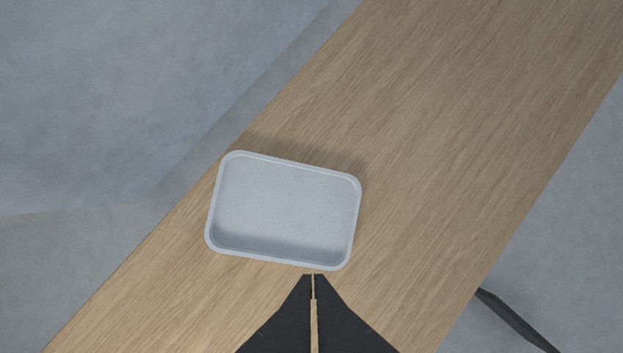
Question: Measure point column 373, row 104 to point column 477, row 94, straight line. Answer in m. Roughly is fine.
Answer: Approx. 0.24 m.

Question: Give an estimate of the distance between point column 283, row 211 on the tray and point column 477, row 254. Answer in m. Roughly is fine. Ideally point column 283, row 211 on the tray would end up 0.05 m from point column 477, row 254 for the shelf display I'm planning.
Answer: Approx. 0.42 m.

